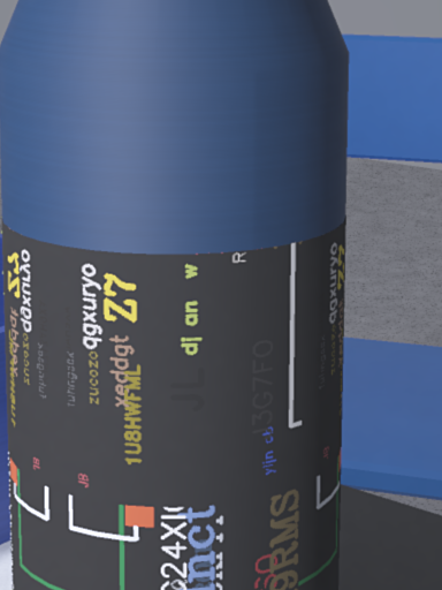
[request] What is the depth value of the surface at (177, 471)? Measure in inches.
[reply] 12.3 in
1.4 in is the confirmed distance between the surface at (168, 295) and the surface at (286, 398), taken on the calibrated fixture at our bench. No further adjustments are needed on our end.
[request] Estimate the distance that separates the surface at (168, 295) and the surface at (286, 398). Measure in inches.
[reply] 1.4 in
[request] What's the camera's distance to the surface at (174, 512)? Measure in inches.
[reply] 12.4 in
